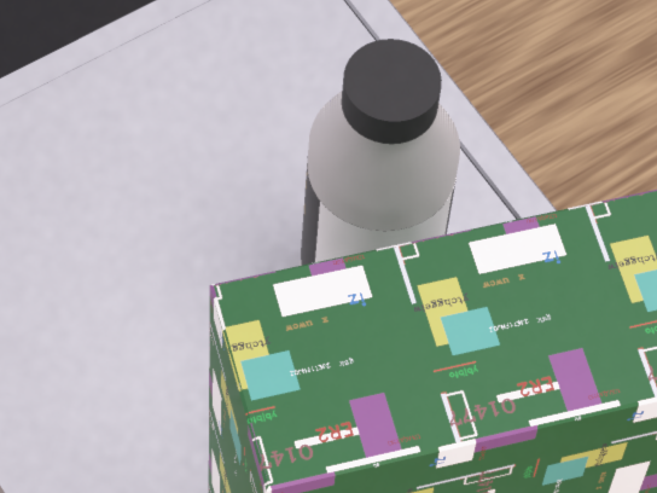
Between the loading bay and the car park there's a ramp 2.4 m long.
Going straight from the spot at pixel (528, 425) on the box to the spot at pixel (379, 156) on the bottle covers 0.173 m.
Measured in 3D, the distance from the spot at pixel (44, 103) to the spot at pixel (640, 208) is 0.312 m.
